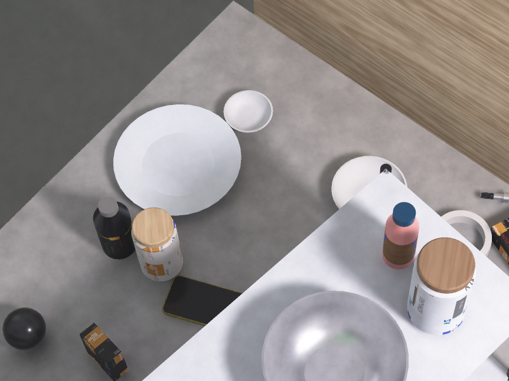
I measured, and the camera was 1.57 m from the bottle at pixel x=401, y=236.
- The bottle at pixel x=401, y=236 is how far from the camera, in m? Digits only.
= 1.57
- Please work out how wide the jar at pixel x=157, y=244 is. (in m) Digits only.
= 0.06
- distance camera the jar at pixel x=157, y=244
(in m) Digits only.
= 1.82
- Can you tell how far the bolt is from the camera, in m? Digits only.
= 1.99
